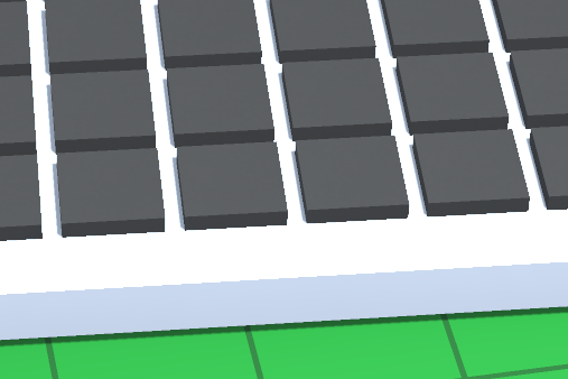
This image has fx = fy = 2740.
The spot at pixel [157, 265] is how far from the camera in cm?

About 41.8 cm

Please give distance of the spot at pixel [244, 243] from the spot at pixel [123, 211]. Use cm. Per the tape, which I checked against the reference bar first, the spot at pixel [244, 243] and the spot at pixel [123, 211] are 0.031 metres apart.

3.1 cm

